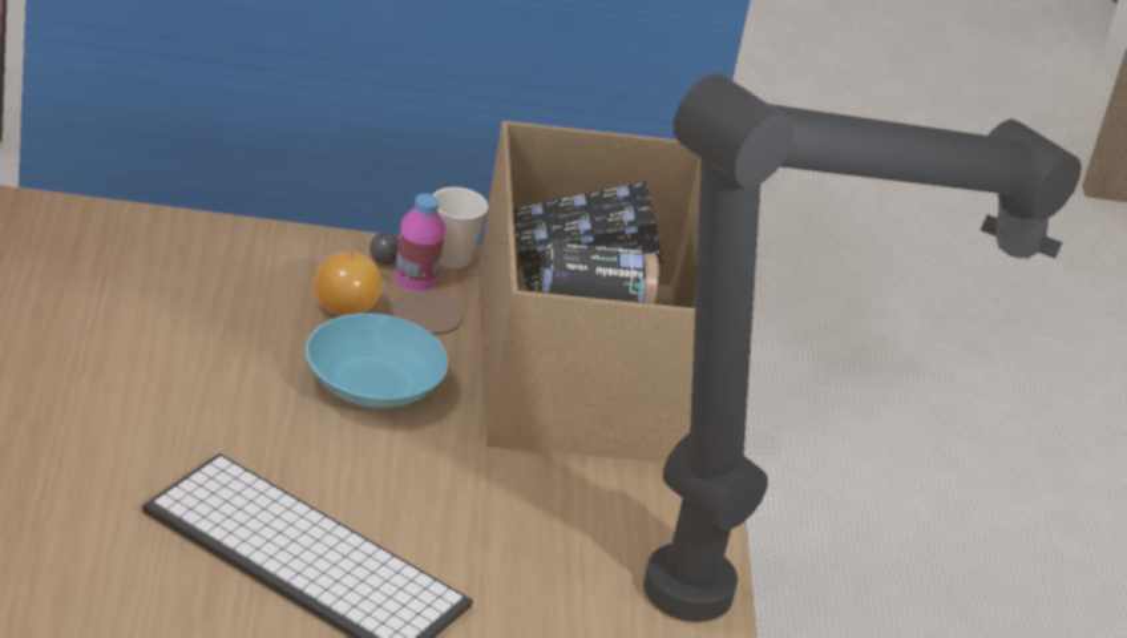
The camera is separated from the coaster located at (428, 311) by 3.18 meters.
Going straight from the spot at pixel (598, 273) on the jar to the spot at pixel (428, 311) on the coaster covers 0.31 meters.
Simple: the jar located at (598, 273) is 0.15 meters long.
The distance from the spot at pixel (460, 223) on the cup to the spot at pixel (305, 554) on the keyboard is 0.68 meters.
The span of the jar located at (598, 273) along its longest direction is 0.15 meters.
